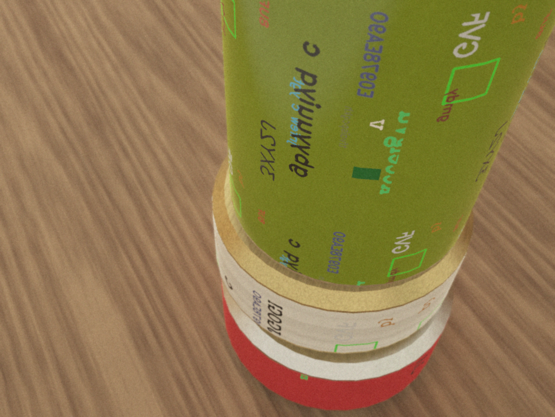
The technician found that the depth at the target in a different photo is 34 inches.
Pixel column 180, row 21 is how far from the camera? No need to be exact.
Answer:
14 inches
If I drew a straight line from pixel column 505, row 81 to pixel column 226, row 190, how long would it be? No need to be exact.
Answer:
4 inches
